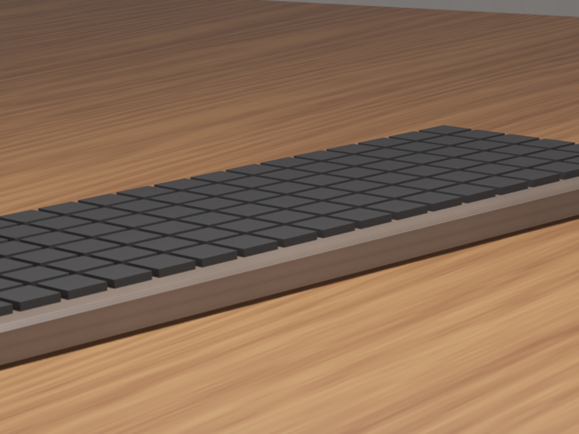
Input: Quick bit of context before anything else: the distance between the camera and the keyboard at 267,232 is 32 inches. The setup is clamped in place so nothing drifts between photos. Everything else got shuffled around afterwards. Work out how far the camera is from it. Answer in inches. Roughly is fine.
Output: 32
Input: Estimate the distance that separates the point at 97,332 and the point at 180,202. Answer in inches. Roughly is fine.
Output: 6
